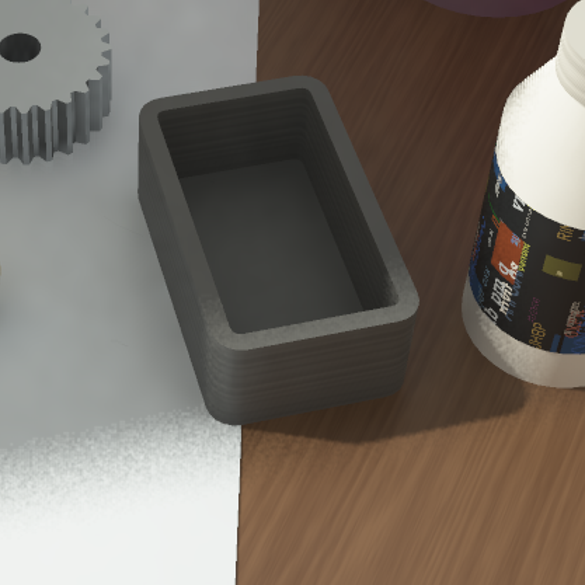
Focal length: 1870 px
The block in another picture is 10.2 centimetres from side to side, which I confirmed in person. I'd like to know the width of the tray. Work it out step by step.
Depth ≈ 50.8 cm
Edge pixels: (166, 281), (381, 212)
Span in pixels = sqrt((381 - 166)^2 + (281 - 212)^2) = 226 px
Real span = depth * span in pixels / focal length = 50.8 * 226 / 1870 = 6.1 cm
